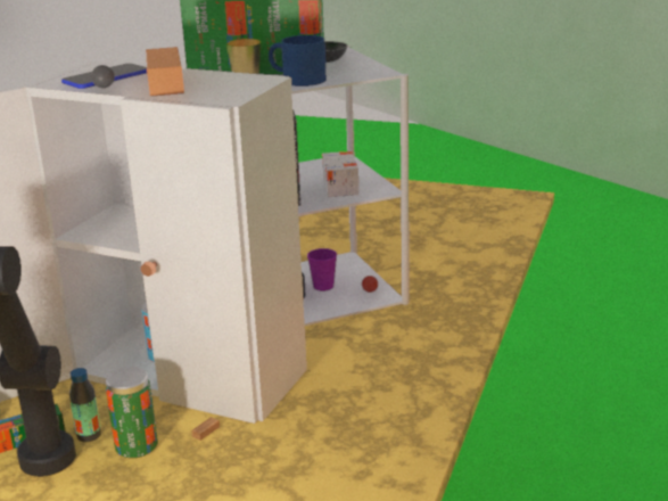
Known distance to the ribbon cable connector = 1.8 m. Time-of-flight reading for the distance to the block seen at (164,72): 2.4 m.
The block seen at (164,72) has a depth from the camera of 2.4 m.
